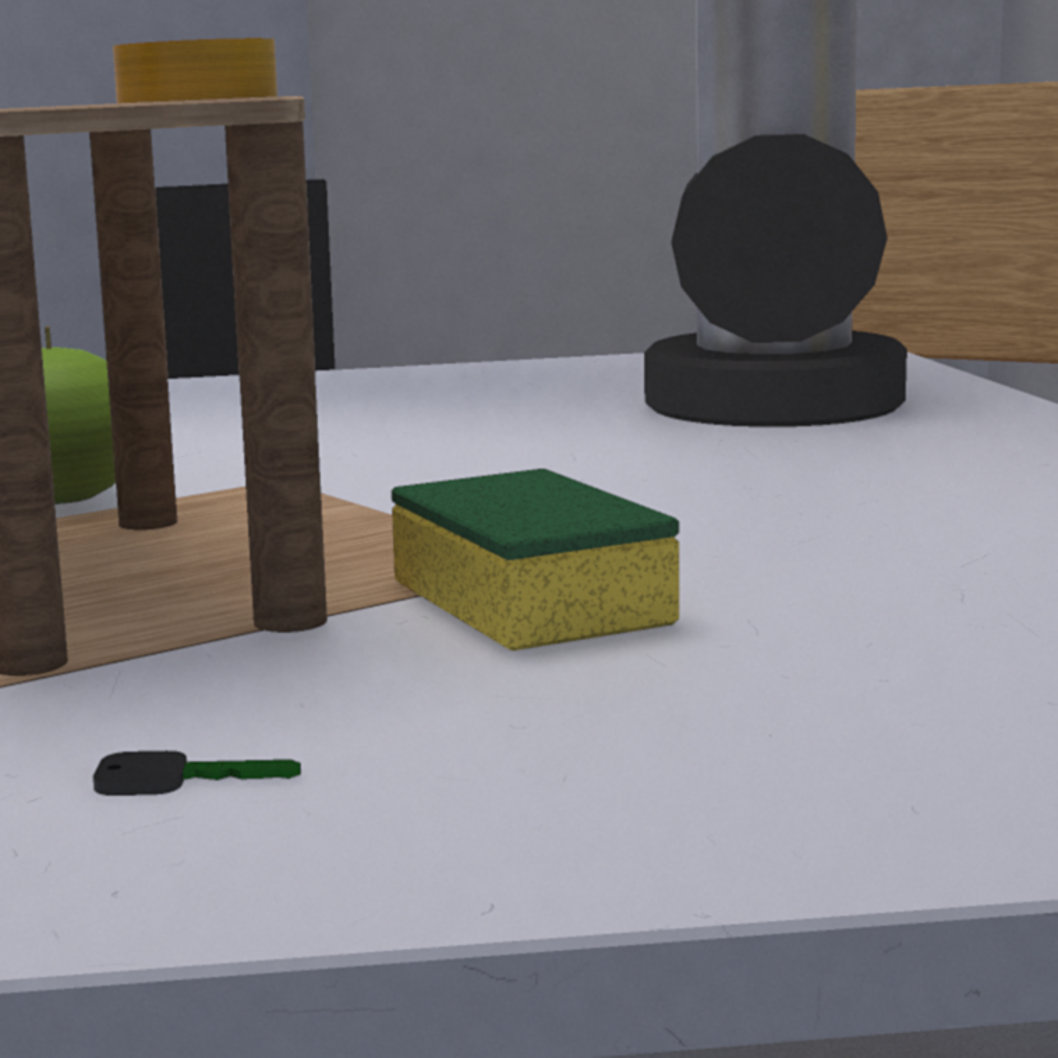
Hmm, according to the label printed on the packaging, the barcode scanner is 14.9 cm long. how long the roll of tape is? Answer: 5.3 cm.
